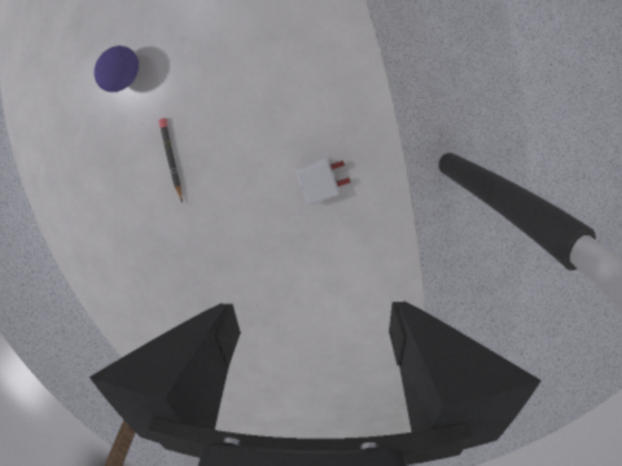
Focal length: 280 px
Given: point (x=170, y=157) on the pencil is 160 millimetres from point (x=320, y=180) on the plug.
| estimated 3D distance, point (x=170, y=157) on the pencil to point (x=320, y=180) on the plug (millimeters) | 160 |
